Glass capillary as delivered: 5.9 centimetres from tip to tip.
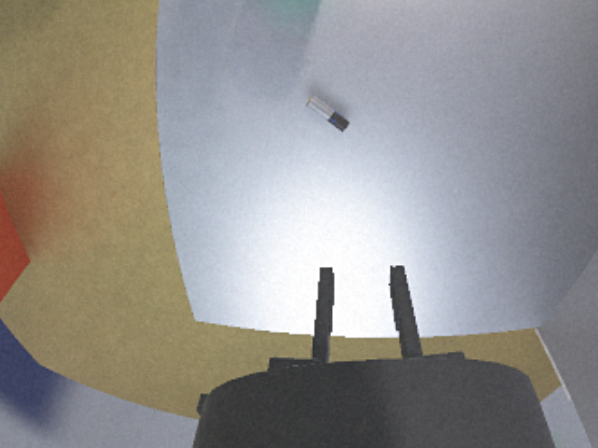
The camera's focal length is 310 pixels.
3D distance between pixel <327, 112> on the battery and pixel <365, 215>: 15.2 centimetres
